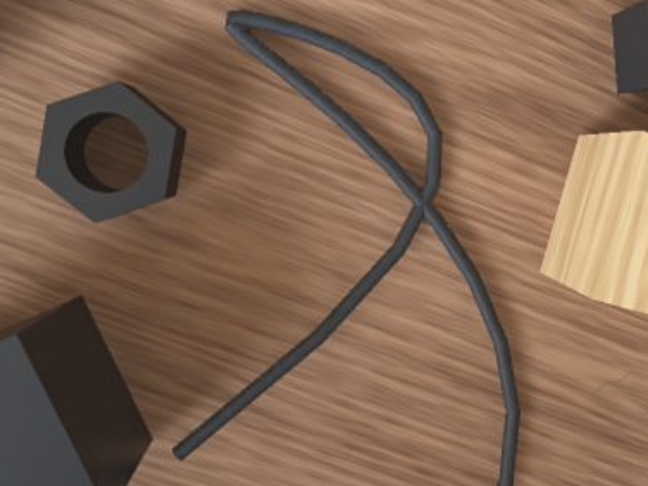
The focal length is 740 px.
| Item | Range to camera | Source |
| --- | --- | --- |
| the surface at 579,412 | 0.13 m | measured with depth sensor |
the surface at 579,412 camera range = 0.13 m.
